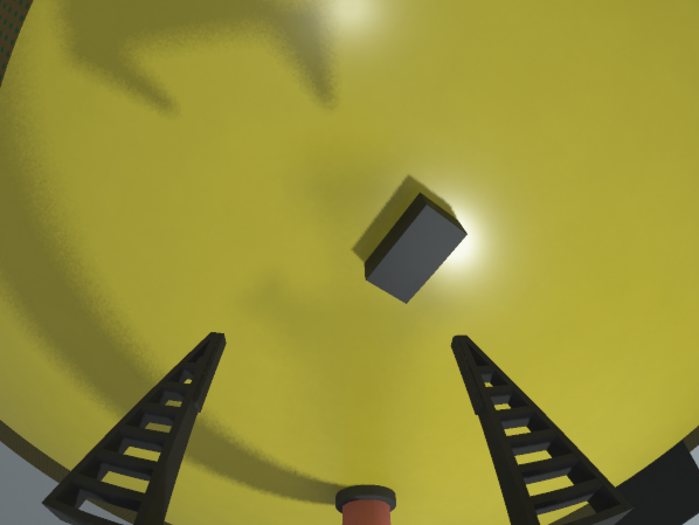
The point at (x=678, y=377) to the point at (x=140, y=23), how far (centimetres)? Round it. 73cm
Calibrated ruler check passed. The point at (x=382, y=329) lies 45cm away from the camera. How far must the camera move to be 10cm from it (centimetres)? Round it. 35cm
